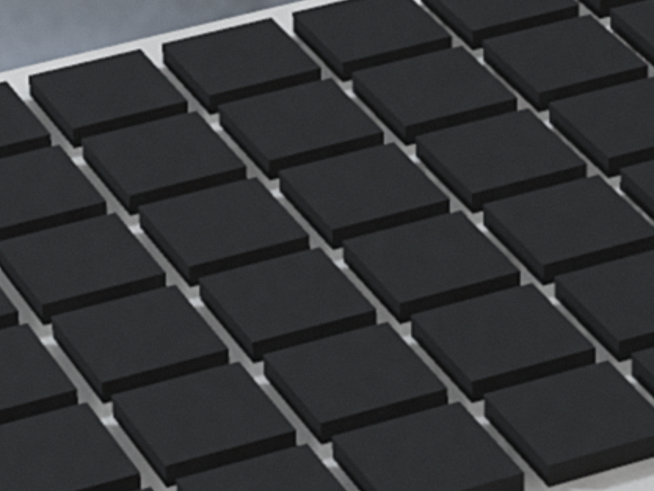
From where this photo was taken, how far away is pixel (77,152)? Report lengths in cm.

51.5 centimeters

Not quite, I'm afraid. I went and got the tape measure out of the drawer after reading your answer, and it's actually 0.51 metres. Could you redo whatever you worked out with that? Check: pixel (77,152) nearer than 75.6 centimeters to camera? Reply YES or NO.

YES

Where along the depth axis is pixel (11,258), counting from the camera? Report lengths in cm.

48.3 centimeters

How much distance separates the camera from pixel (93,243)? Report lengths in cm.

48.5 centimeters

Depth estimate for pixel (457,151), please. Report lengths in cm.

50.2 centimeters

